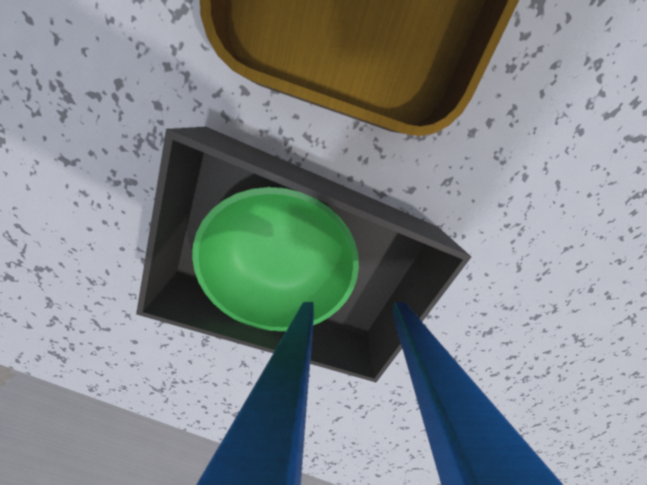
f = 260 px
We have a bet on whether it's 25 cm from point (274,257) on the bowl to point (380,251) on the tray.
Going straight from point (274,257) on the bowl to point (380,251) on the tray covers 7 cm.
